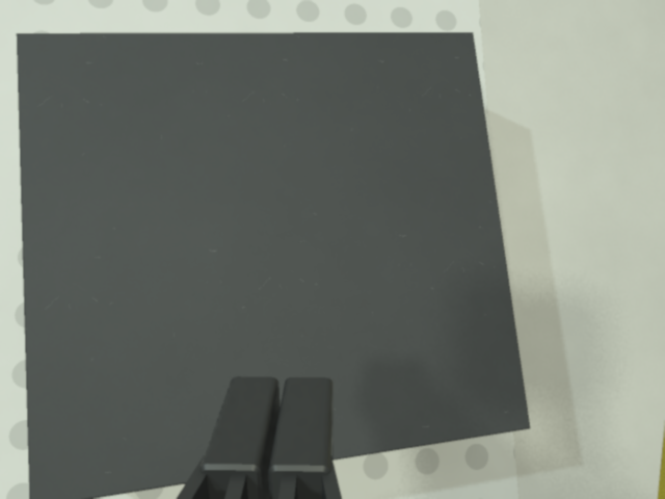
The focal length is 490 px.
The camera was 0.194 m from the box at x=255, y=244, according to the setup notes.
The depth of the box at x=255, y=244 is 0.194 m.
